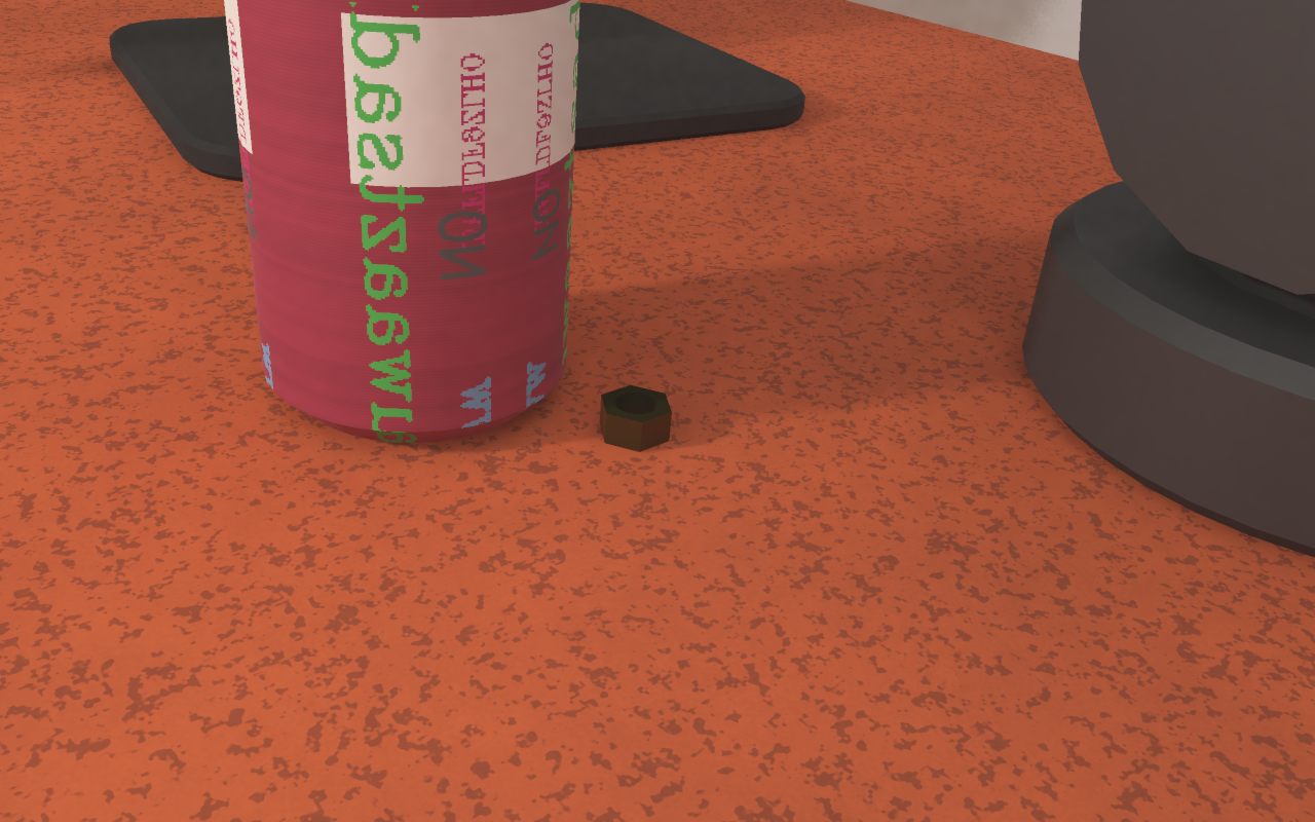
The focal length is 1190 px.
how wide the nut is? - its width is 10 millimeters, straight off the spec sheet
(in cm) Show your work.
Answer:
True span = 1.0 cm (as stated)
There's nothing to calculate: the width is 1.0 cm.
